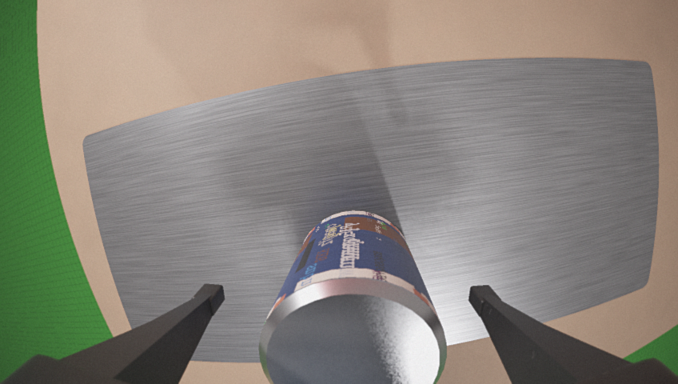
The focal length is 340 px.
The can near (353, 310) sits 110 millimeters from the camera.
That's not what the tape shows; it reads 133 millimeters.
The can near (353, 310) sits 133 millimeters from the camera.
